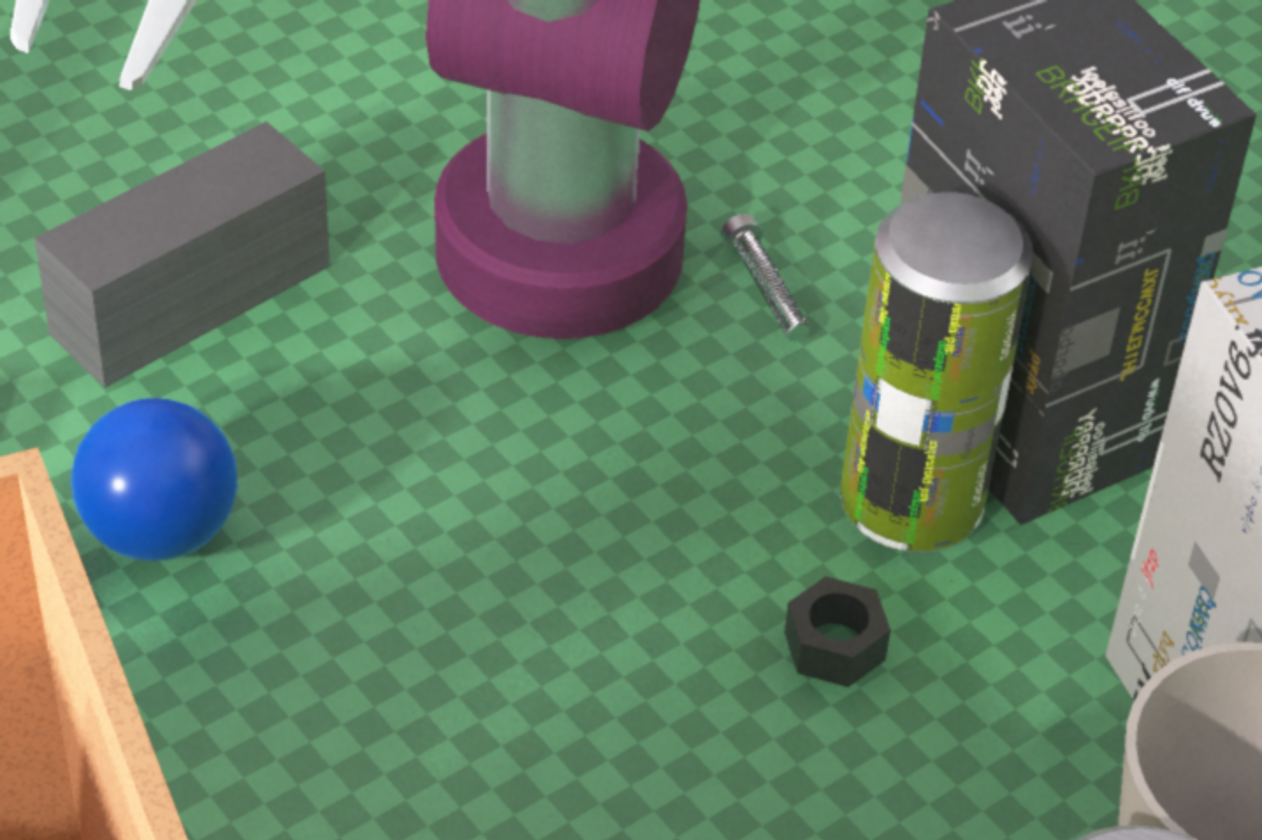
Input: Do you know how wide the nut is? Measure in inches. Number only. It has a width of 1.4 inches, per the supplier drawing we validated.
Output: 1.4
